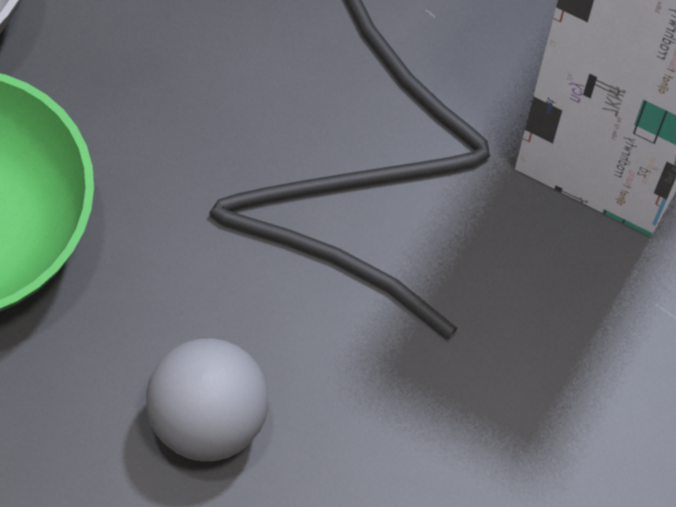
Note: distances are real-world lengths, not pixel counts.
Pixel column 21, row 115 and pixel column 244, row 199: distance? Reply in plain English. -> roughly 9 cm
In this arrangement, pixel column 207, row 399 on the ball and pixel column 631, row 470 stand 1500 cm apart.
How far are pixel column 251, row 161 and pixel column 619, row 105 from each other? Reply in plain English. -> It's about 15 cm.
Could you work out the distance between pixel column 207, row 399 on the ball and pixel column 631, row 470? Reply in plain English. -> It looks closer to 15.7 cm, so I'd double-check that 1500 cm.
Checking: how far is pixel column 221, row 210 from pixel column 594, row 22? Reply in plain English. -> The distance is about 16.6 cm.
